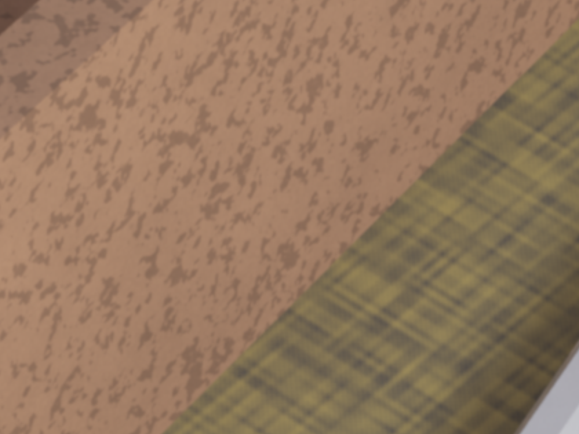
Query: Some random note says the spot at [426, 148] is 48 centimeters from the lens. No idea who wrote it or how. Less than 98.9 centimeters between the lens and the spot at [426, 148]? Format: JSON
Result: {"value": true}
